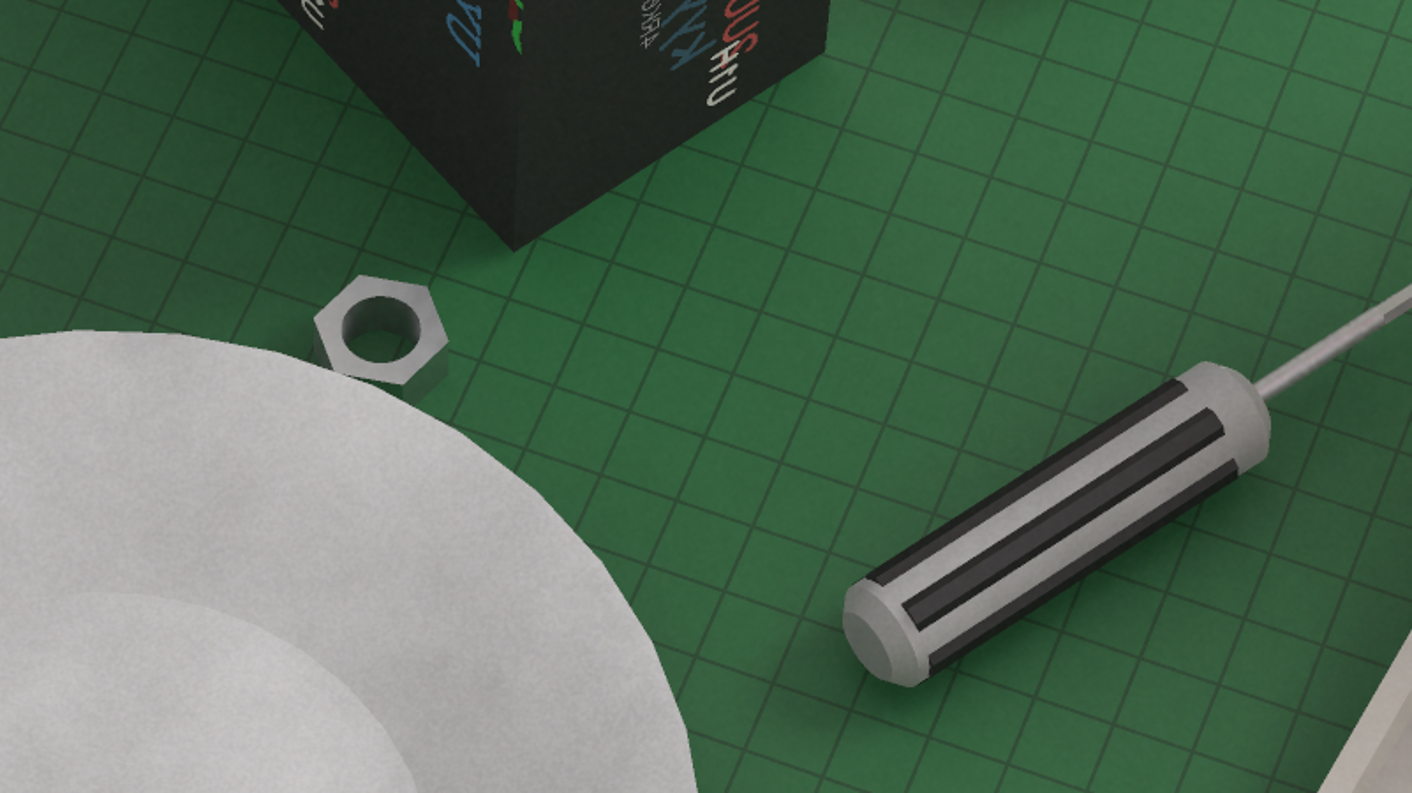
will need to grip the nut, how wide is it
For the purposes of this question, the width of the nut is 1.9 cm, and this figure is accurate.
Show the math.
Actual span = 1.9 cm (from the question)
So the width is 1.9 cm.
